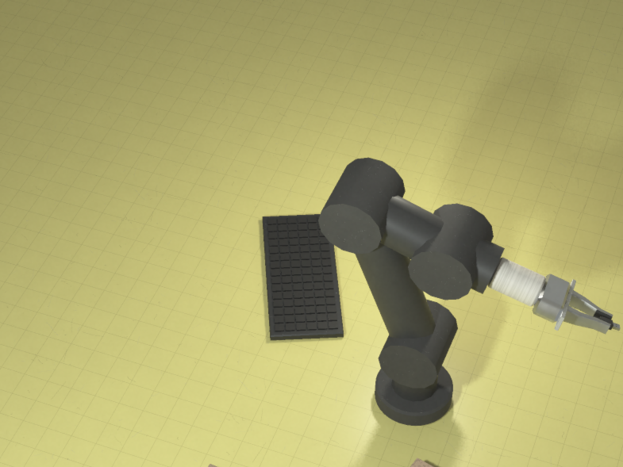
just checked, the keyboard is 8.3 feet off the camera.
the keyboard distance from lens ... 8.3 feet
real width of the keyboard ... 0.4 feet
